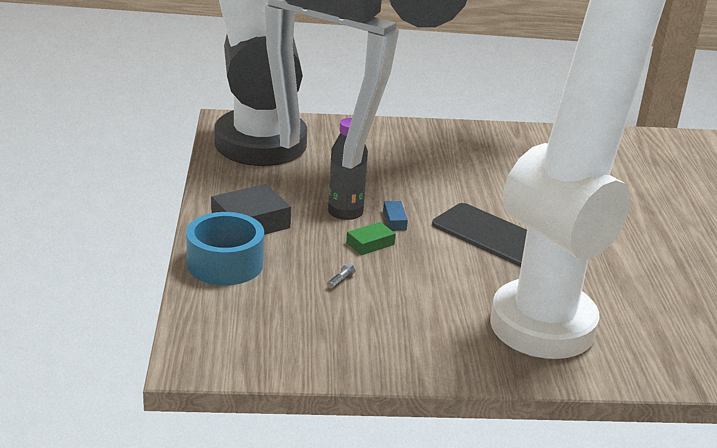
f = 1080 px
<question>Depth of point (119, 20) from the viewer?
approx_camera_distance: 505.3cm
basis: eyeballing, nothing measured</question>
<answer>450.6cm or so.</answer>
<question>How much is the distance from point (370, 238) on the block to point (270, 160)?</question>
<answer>My estimate is 26cm.</answer>
